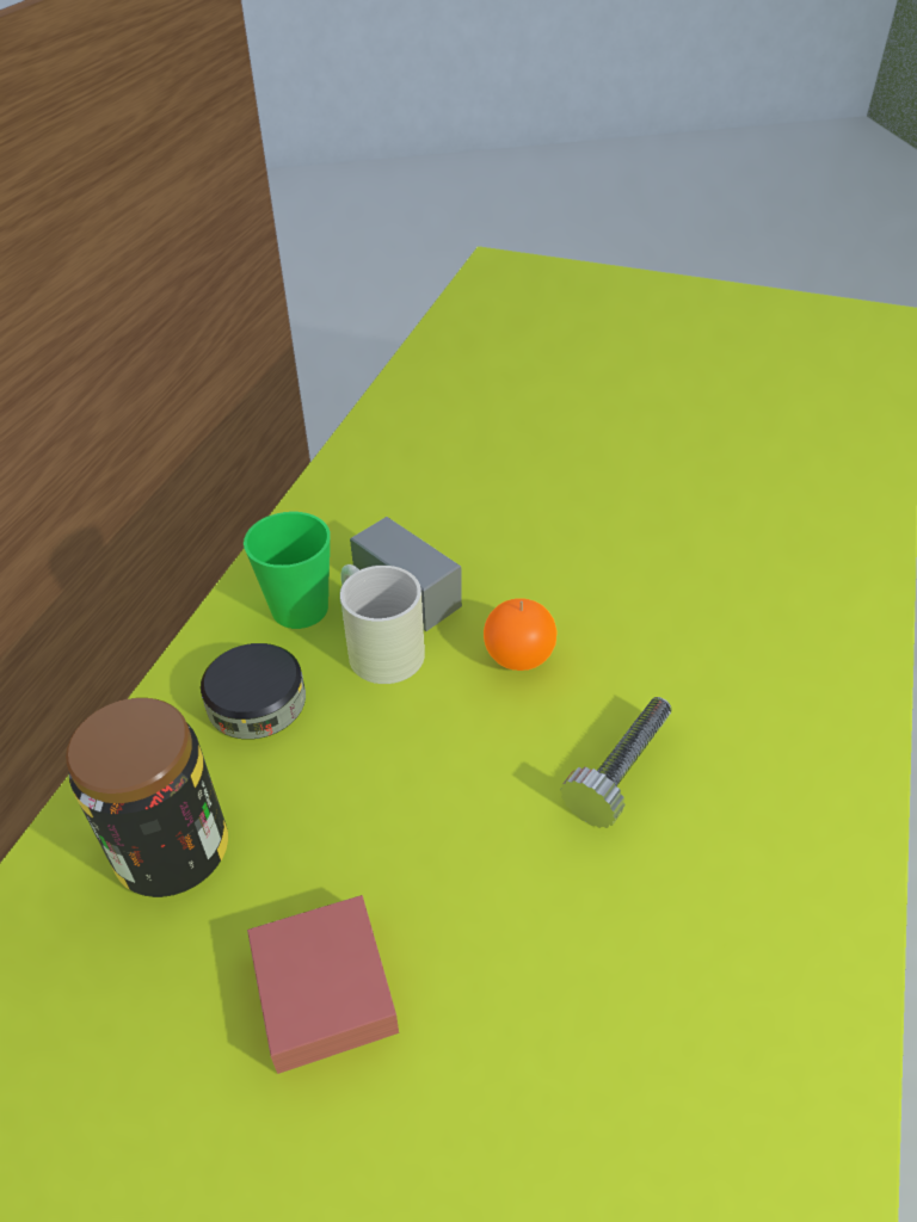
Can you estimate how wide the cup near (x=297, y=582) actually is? Just about 6.6cm.
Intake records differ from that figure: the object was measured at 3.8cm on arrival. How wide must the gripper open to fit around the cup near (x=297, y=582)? 3.8cm
